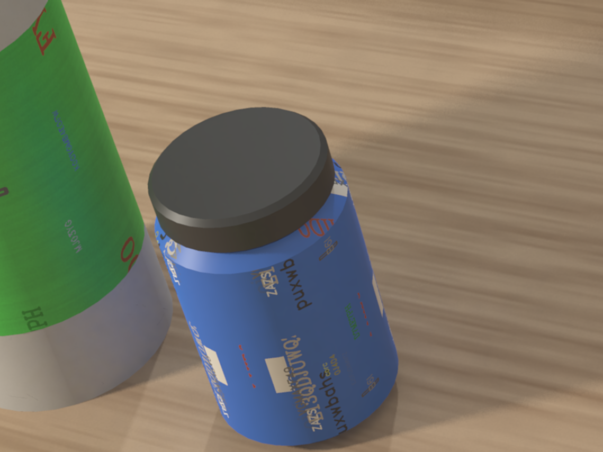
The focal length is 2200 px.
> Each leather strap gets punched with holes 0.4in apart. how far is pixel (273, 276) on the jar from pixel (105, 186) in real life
3.9in
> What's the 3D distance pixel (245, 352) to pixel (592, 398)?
4.8in
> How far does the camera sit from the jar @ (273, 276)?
28.7in
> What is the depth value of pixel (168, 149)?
29.7in
